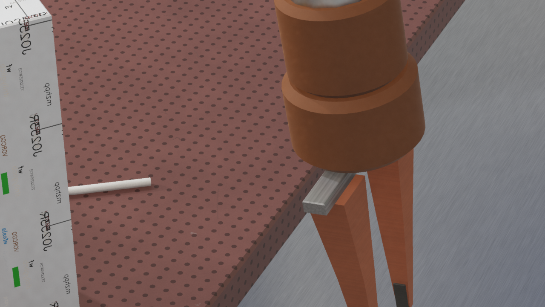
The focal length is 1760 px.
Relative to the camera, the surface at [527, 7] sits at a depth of 2.75 metres.
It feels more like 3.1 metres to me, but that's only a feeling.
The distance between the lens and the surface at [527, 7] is 2.75 metres.
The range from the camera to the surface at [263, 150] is 1.08 metres.
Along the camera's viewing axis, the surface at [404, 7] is 1.23 metres out.
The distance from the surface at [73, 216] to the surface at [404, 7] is 0.32 metres.
